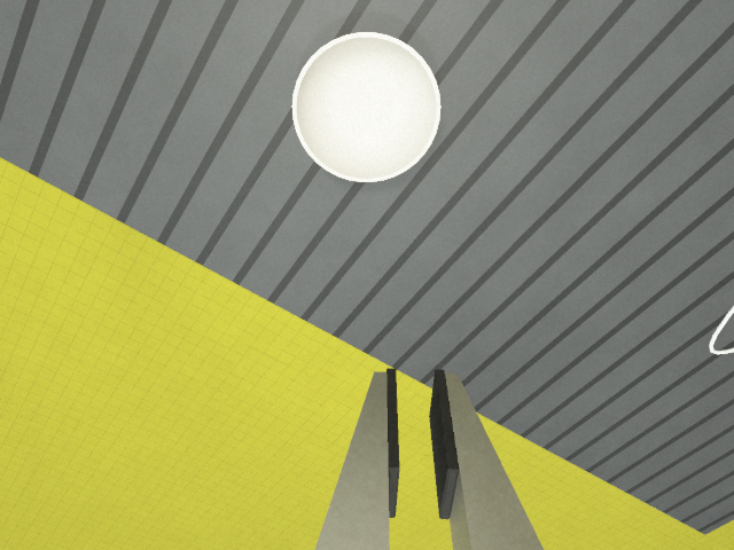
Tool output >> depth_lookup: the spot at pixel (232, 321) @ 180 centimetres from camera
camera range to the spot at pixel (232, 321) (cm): 180
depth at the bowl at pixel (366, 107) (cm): 45
